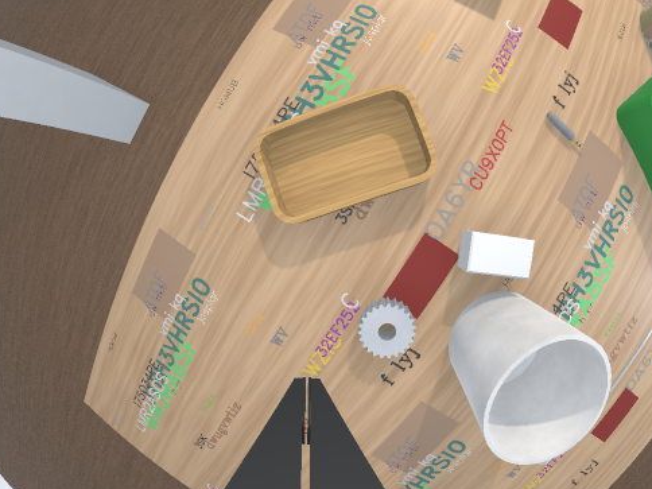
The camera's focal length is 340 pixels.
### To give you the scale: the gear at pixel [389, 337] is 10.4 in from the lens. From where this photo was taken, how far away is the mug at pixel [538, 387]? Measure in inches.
~9 in

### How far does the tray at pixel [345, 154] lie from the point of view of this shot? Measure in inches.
~10.6 in

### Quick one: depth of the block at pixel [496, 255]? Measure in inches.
~9.1 in

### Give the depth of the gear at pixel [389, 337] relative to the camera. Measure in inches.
10.4 in

